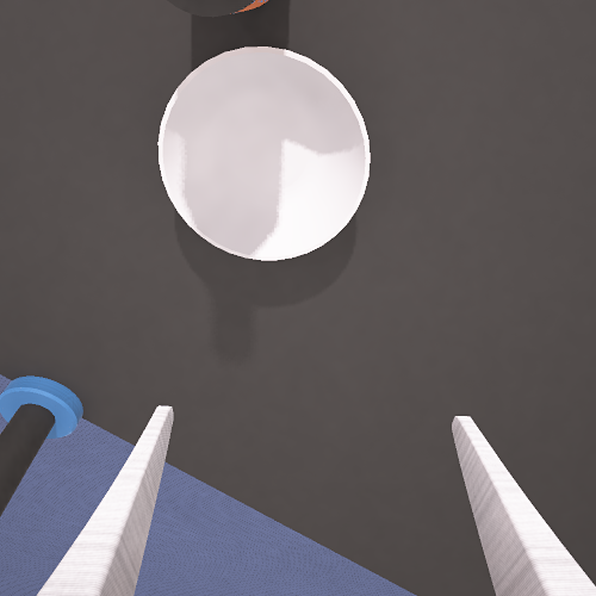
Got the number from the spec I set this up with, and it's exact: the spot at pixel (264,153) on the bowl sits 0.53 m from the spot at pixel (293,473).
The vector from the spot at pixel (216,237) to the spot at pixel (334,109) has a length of 0.155 m.
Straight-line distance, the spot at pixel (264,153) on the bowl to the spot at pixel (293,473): 0.53 m.
